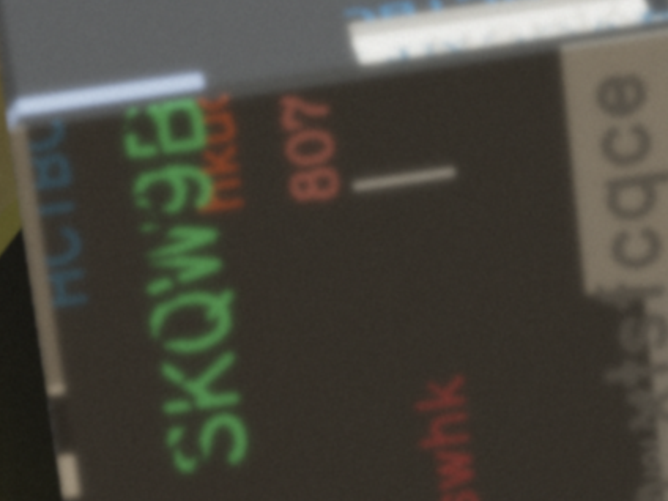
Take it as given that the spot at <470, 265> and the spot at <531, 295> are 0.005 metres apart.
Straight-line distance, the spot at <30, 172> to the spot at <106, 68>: 0.01 metres.
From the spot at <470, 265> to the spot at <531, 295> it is 0.005 metres.
